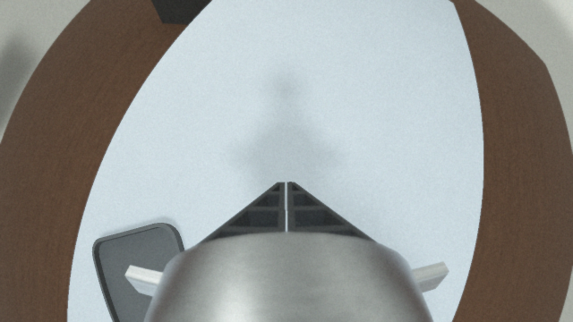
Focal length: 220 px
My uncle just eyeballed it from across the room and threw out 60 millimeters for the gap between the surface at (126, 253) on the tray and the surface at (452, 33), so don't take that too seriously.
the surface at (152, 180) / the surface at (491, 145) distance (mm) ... 2178
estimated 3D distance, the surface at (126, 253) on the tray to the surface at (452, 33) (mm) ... 698
